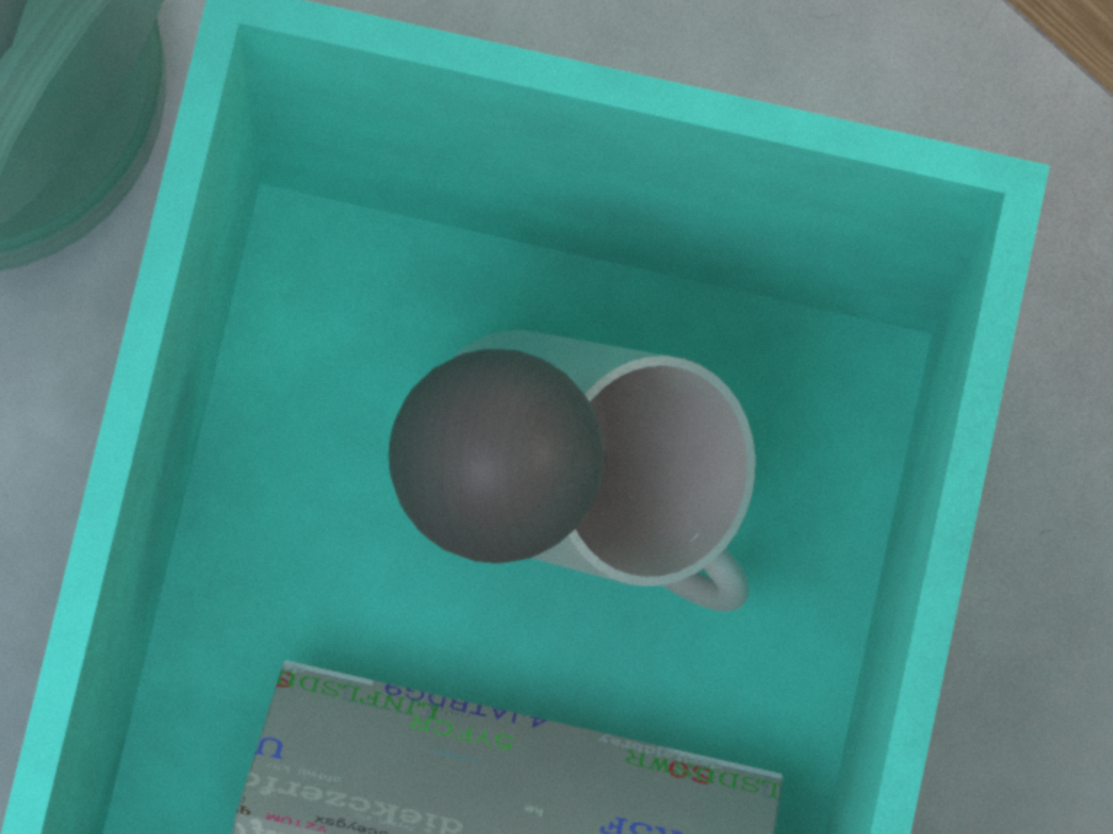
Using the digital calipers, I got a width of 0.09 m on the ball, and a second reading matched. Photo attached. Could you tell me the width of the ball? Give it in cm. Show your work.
Real span = 9.0 cm, as given
No estimate is needed, so the answer is 9.0 cm.
